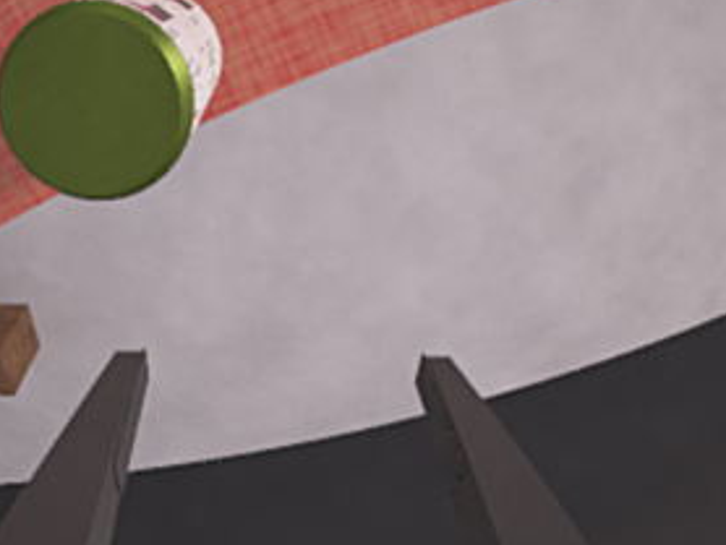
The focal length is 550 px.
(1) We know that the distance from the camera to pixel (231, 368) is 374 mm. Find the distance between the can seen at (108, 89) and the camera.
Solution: ~163 mm
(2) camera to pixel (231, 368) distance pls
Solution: 374 mm
